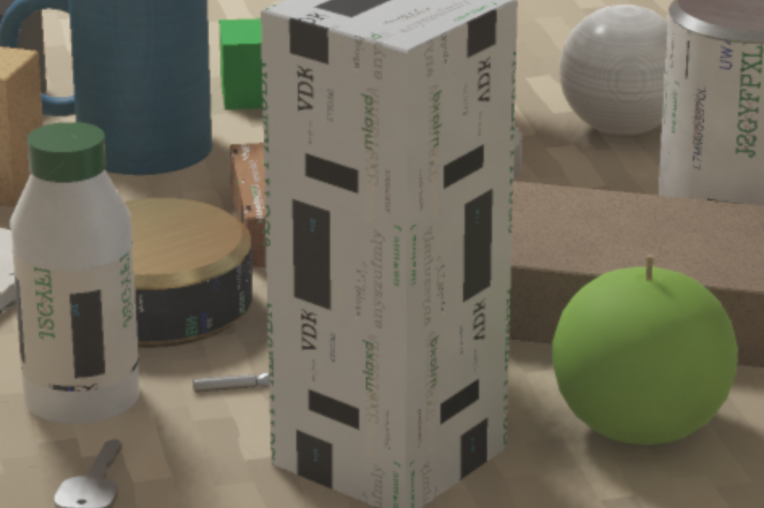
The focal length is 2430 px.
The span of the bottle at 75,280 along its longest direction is 122 mm.
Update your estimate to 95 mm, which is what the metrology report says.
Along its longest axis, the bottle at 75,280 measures 95 mm.
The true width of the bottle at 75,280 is 36 mm.
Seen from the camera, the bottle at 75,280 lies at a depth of 740 mm.
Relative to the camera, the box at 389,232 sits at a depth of 675 mm.
